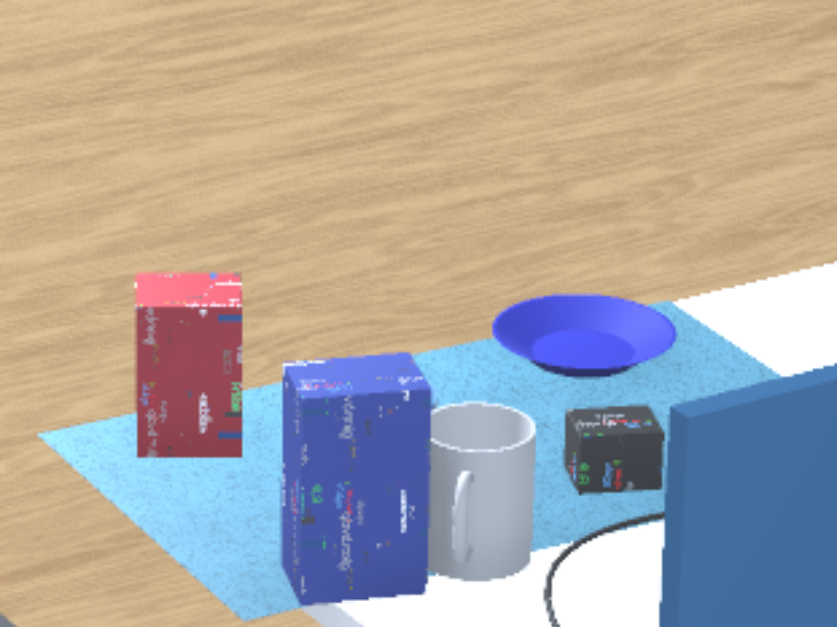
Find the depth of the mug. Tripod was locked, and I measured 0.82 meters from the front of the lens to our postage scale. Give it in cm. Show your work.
True span ≈ 7.3 cm
Edge pixels: (431, 492), (531, 492)
Span in pixels = 531 - 431 = 100 px
Focal length ≈ 4220 px
Depth = focal length × true span / span in pixels = 4220 × 7.3 / 100 = 308.1 cm
